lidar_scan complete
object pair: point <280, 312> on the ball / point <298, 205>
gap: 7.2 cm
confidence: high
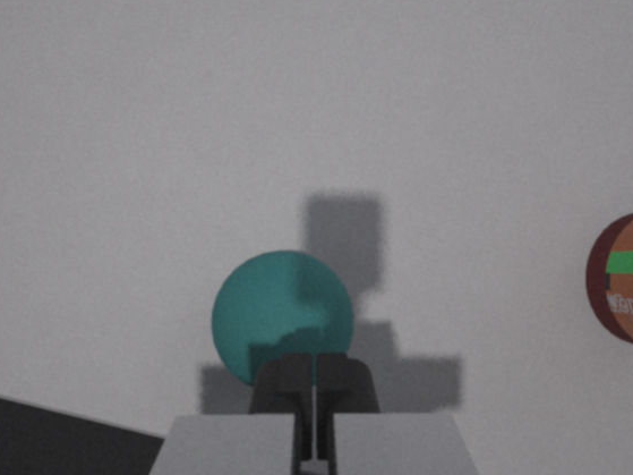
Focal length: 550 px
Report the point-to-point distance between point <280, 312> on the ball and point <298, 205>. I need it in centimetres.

7.2

